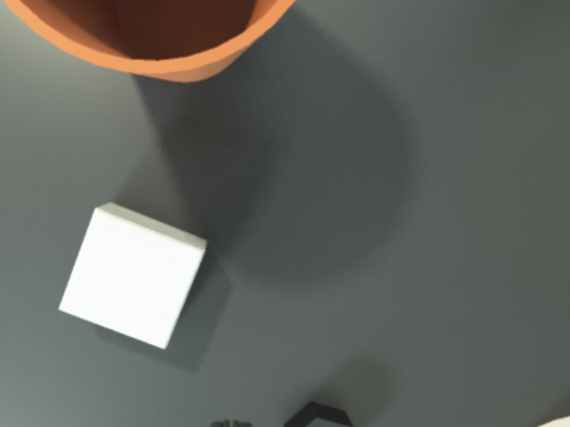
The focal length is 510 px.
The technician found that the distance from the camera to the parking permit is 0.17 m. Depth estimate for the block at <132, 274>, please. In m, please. The distance between the lens and the block at <132, 274> is 0.206 m.
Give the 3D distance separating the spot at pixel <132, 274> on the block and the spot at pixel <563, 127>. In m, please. The straight-line distance between the spot at pixel <132, 274> on the block and the spot at pixel <563, 127> is 0.207 m.
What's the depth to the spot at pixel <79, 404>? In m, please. The z-distance from the camera to the spot at pixel <79, 404> is 0.24 m.
